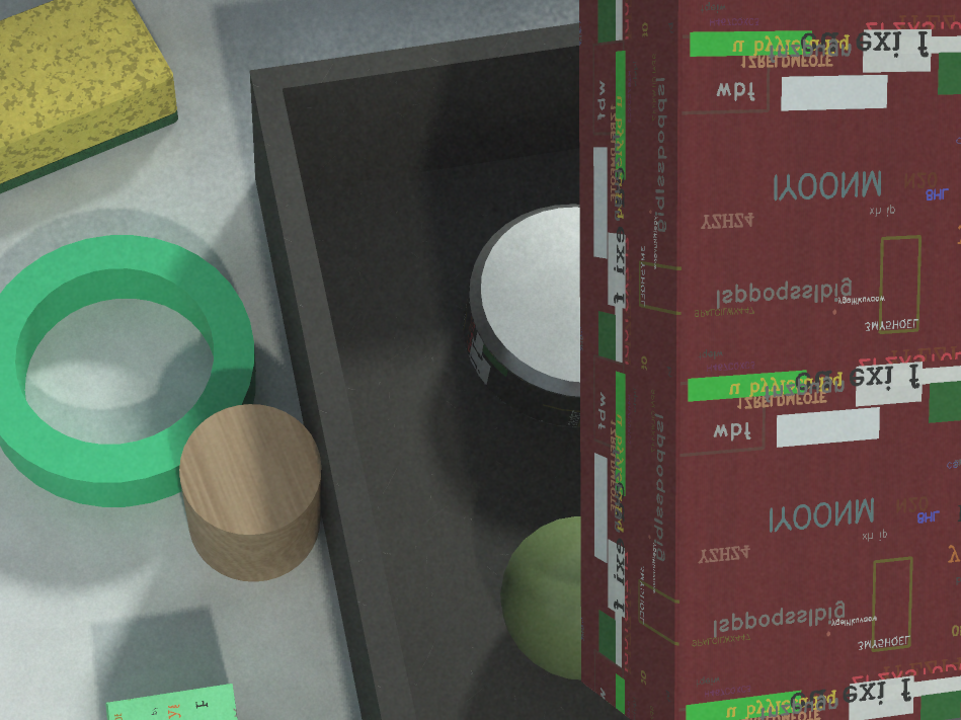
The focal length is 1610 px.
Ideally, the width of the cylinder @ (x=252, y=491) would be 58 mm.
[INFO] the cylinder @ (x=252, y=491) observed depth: 565 mm
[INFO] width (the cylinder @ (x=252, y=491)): 48 mm
